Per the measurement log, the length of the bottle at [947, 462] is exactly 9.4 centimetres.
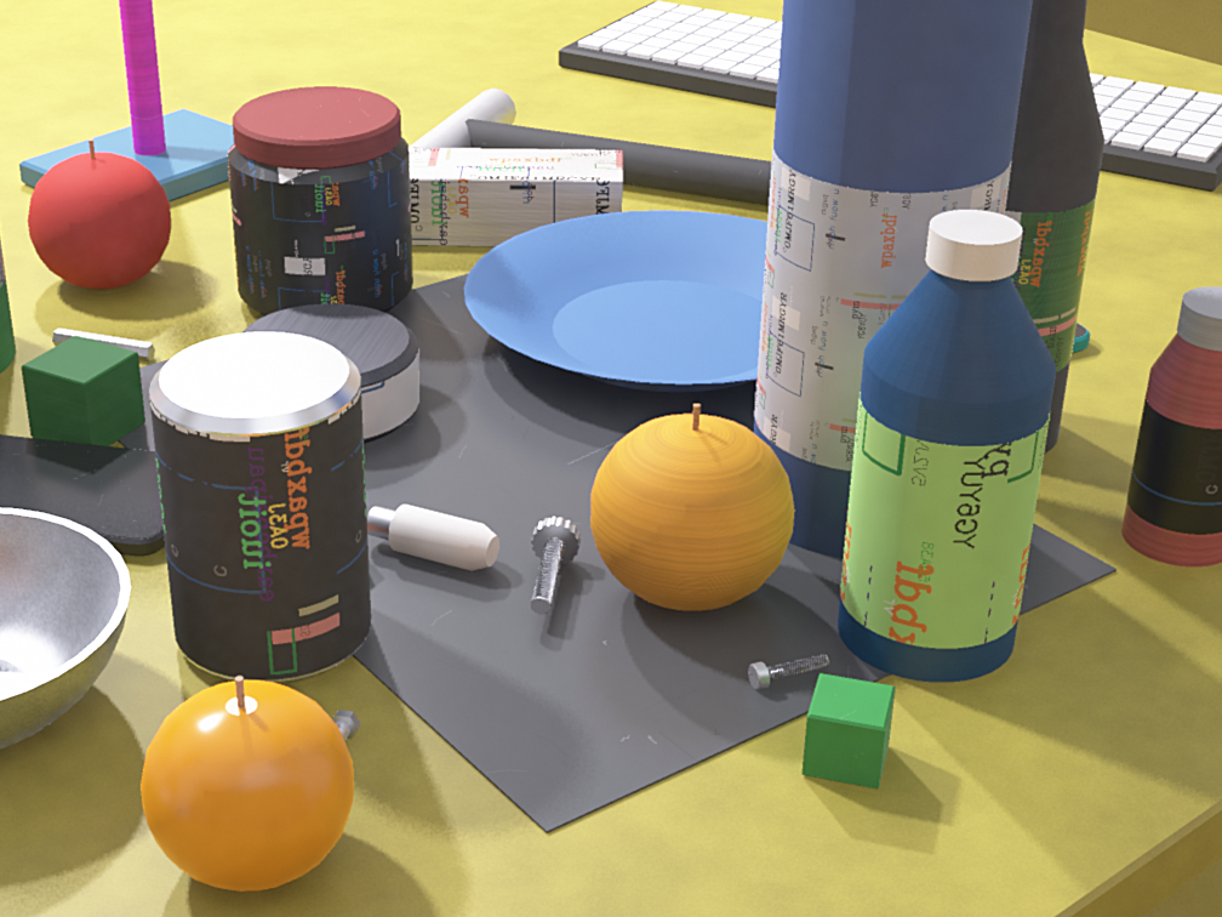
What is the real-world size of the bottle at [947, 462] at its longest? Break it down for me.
Real size ≈ 9.4 cm (given)
There's nothing to calculate: the length is 9.4 cm.
